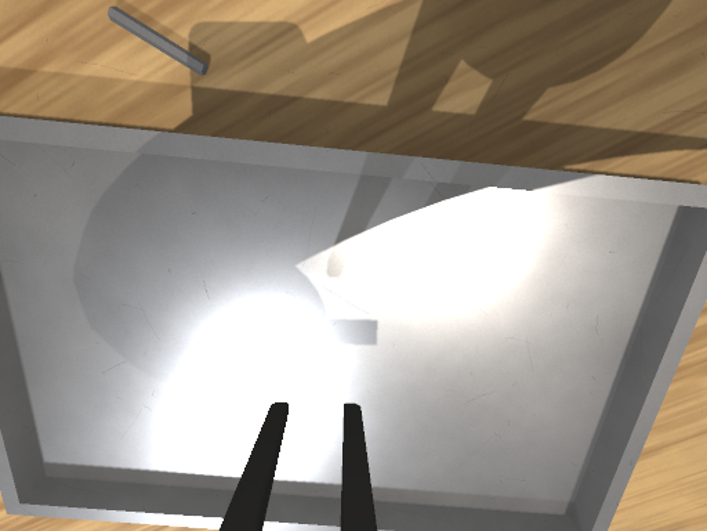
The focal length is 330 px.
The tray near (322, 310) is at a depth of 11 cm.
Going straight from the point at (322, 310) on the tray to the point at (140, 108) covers 7.9 cm.
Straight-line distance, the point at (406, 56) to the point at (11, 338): 15.4 cm.
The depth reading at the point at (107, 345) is 11.4 cm.
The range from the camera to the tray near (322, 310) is 11 cm.
